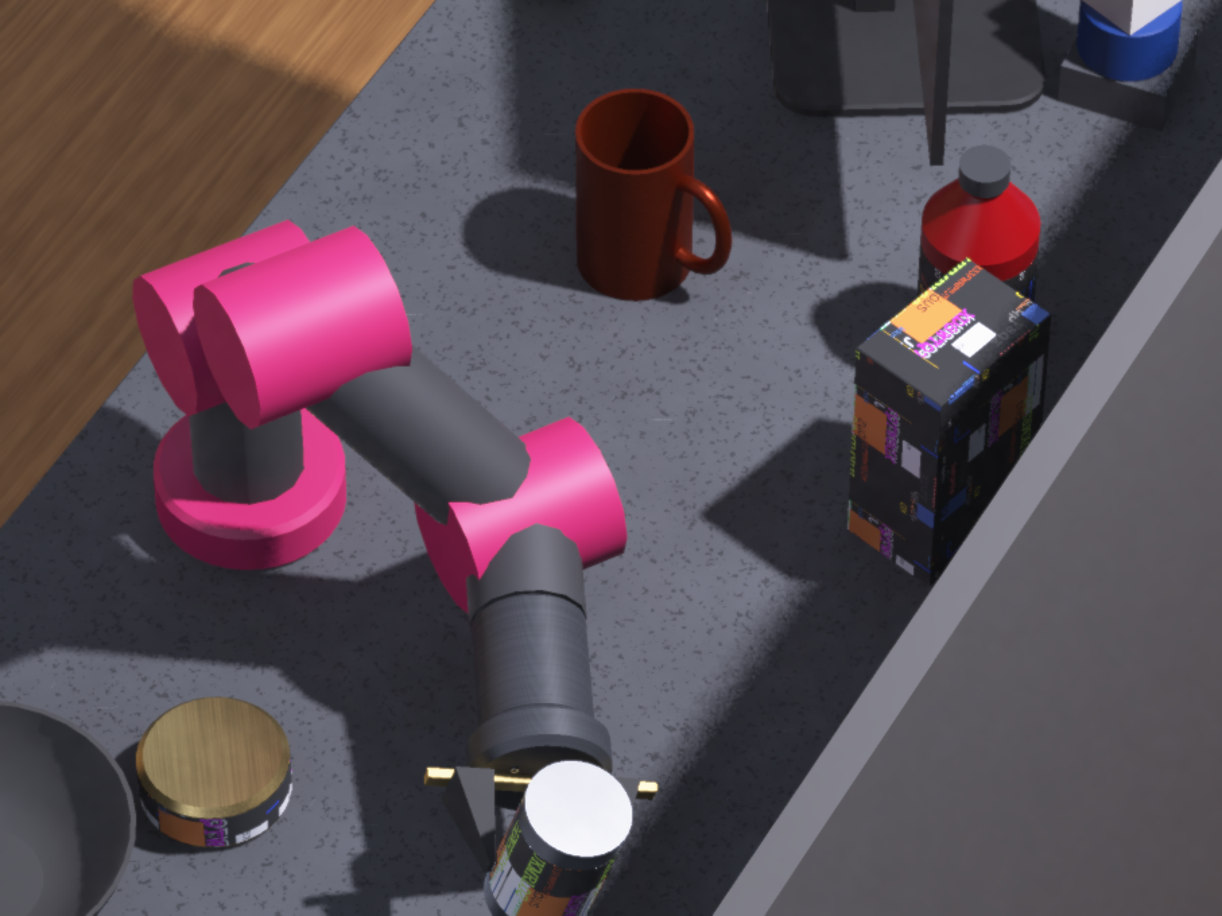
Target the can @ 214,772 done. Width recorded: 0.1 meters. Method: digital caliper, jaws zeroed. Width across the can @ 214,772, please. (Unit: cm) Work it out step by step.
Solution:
Real size ≈ 10.0 cm (as stated)
There's nothing to calculate: the width is 10.0 cm.
